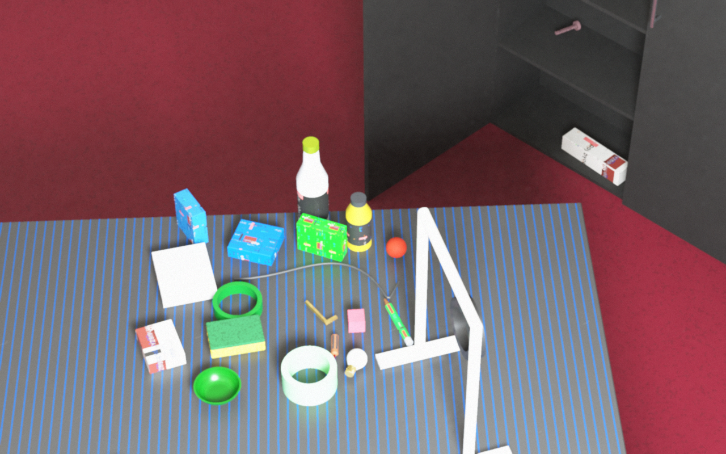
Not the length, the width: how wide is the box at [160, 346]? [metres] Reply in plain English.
That'd be about 0.07 metres.

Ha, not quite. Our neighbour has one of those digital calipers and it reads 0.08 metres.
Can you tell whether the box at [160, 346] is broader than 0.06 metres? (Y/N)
Y

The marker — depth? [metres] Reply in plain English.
It's 3.63 metres away.

